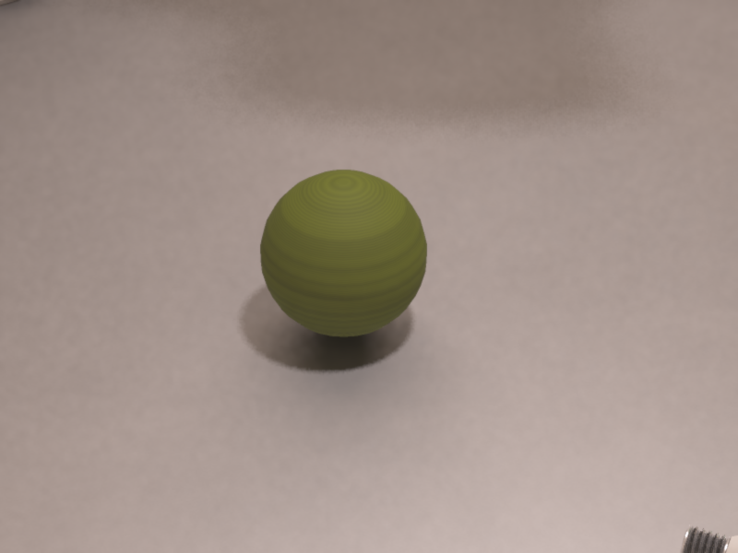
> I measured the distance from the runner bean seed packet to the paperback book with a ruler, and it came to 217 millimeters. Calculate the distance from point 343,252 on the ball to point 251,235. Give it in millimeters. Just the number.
96
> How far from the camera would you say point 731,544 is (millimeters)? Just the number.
408
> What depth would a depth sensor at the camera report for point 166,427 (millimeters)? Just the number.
474
